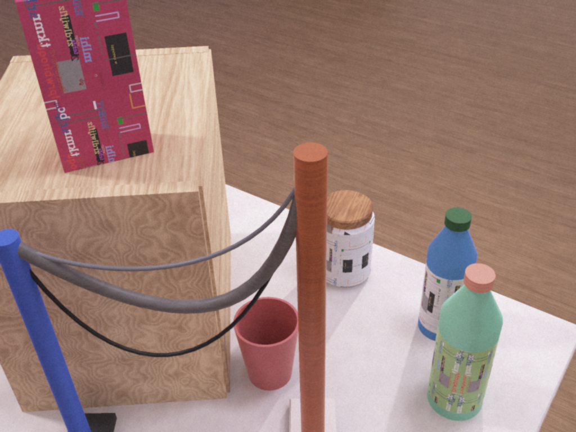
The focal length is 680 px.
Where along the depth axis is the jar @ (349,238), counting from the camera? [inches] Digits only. 35.7
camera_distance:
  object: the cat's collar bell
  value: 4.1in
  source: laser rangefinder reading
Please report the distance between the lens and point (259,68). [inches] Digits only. 110.8
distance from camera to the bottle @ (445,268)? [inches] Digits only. 31.9
